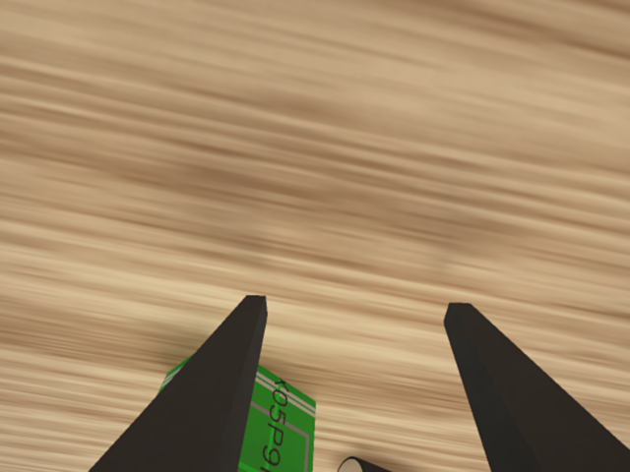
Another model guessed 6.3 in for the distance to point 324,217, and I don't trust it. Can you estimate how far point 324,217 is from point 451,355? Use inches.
Approx. 3.7 in
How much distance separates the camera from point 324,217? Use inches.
Approx. 4.5 in
